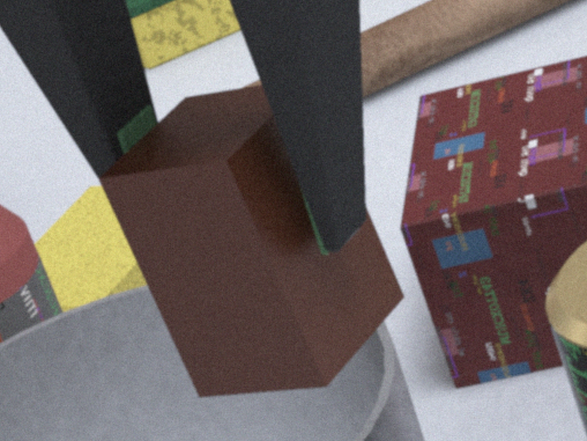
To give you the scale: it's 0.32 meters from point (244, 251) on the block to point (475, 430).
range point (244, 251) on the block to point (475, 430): 0.32 meters.
